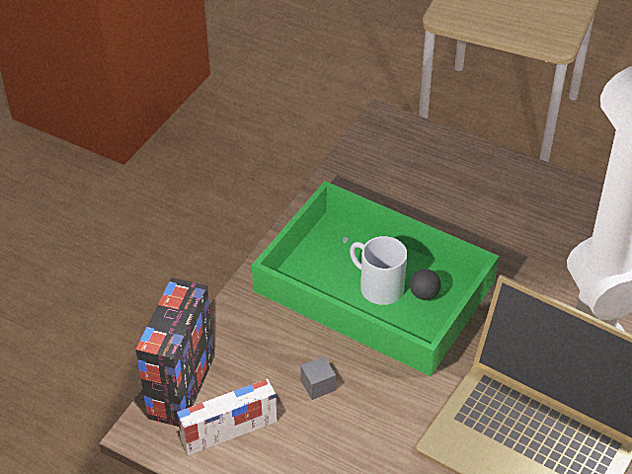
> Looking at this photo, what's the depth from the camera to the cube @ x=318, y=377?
About 2.13 metres
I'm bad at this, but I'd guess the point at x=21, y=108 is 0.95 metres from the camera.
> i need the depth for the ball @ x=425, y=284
About 2.26 metres
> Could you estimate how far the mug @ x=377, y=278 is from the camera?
About 2.24 metres
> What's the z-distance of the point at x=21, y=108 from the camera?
About 3.76 metres
